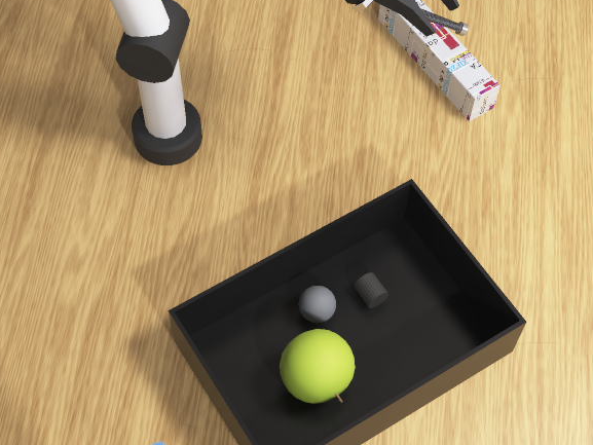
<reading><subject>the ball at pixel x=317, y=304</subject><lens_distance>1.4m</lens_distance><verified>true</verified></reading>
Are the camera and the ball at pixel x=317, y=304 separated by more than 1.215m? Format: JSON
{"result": true}
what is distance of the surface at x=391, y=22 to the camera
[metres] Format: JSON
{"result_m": 1.676}
